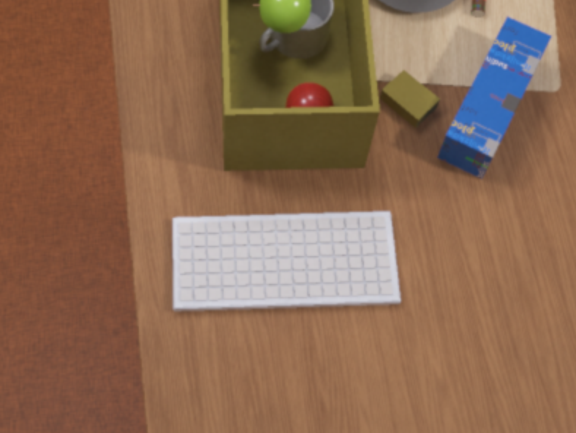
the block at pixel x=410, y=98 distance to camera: 1.63 m
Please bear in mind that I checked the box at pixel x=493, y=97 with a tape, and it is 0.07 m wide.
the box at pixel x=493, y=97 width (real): 0.07 m
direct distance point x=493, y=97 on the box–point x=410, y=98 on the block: 0.12 m
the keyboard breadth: 0.13 m
